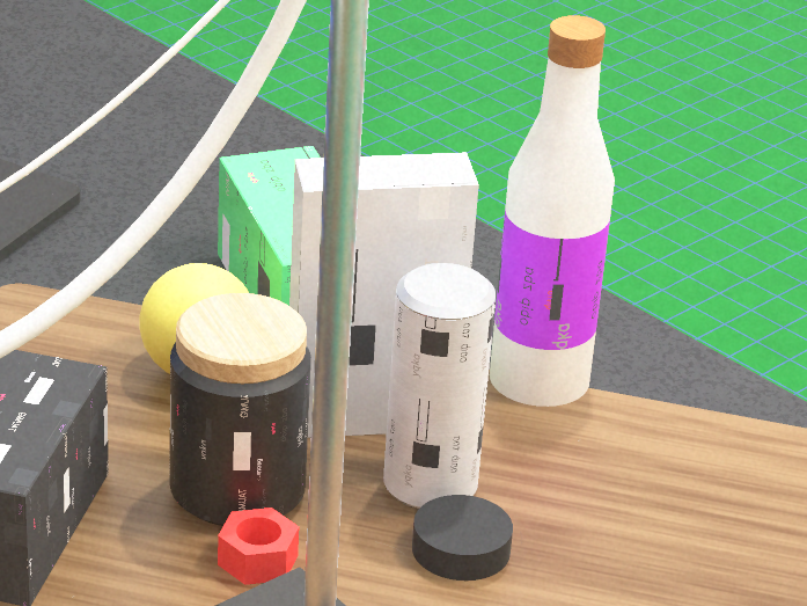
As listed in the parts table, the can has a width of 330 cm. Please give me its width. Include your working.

330 cm can't be right, so I'll go by the picture.
Distance ≈ 131.7 cm
Edges: (390, 383), (486, 390)
Apparent size = √((486 − 390)² + (390 − 383)²) = 96 px
Focal length ≈ 2440 px
Real size = distance × apparent size ÷ focal length = 131.7 × 96 ÷ 2440 = 5.2 cm
